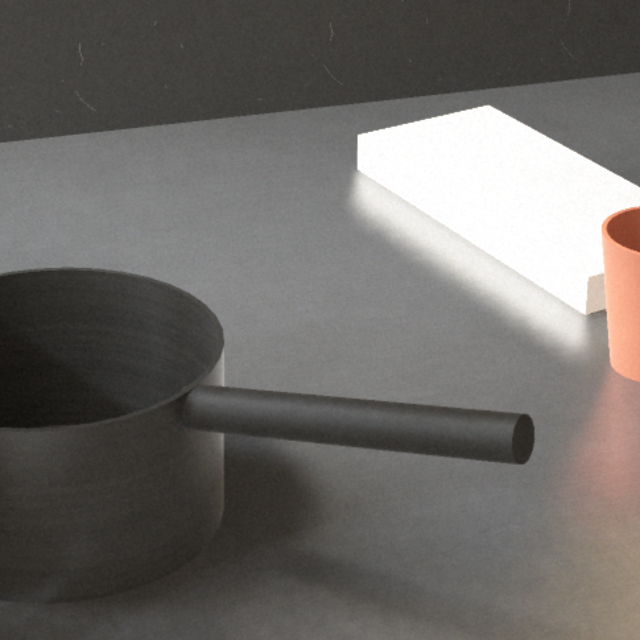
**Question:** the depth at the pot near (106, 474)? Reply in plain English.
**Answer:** Roughly 93.4cm from the viewpoint.

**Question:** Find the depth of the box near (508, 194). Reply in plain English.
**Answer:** It's about 132cm away.

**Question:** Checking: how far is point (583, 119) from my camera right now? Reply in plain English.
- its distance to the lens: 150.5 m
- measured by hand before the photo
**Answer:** That 150.5 m doesn't fit this picture. I'd estimate 150.5cm.

